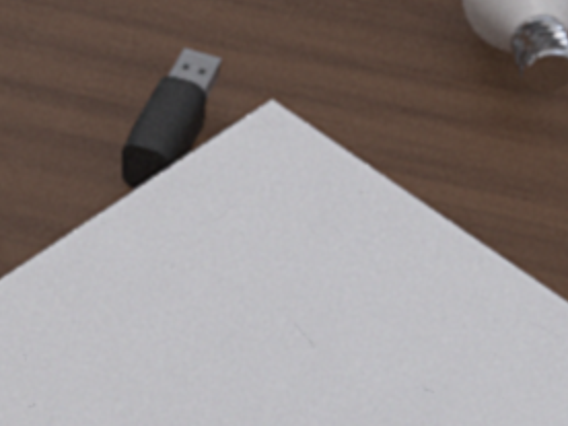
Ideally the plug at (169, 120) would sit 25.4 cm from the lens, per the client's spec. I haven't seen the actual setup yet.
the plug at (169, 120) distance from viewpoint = 26.1 cm
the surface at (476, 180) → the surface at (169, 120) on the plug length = 6.5 cm
